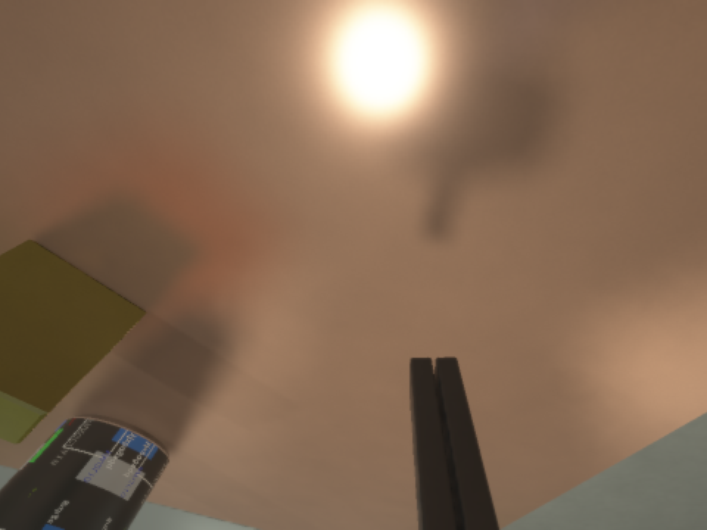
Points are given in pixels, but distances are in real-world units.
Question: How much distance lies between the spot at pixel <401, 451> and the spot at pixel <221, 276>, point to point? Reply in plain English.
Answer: Estimated: 5.6 inches.

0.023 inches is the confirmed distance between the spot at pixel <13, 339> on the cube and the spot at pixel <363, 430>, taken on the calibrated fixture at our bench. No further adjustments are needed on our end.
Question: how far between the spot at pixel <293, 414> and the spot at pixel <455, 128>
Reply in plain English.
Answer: Looks like 6.6 inches.

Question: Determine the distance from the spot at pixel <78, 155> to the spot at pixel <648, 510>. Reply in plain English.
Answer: ~115.1 inches

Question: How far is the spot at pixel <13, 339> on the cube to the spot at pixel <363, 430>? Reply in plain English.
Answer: Roughly 5.9 inches. The 0.023 inches figure must have the wrong number or unit.

